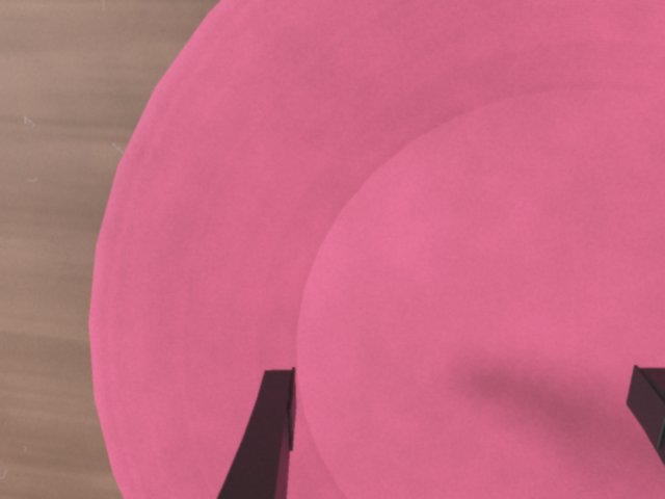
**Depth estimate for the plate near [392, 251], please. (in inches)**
6.6

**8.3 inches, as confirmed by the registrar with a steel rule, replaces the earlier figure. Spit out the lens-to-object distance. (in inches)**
8.3

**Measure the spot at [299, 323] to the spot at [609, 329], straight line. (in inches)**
4

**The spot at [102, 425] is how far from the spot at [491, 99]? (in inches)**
6.6

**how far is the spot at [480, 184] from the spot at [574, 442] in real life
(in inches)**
3.6

